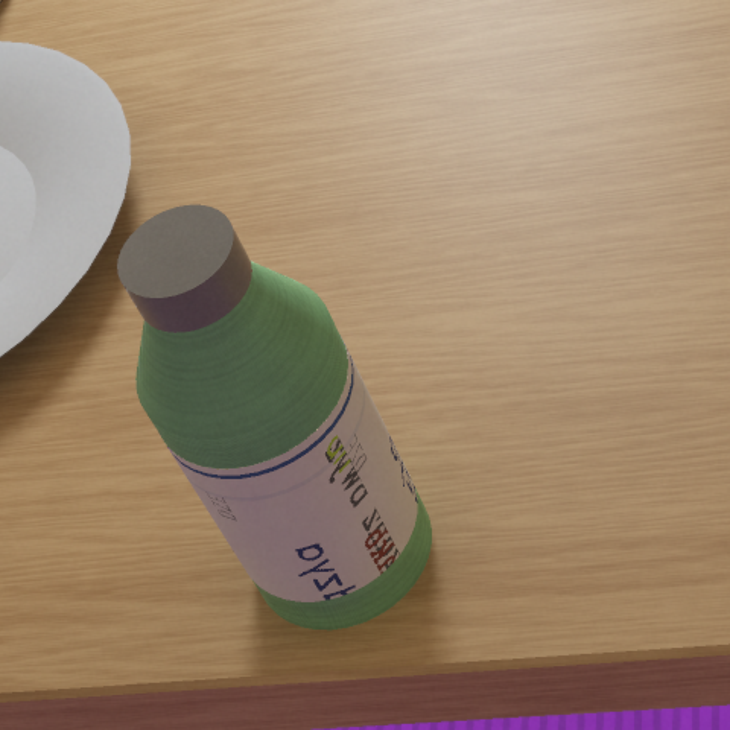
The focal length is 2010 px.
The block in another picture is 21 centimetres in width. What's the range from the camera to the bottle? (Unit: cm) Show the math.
Actual size ≈ 5.2 cm
Opposite edges: (181, 469), (351, 362)
Size in the image = √((351 - 181)² + (469 - 362)²) = 201 px
Distance from the camera = focal length × actual size / size in the image = 2010 × 5.2 / 201 = 52.0 cm
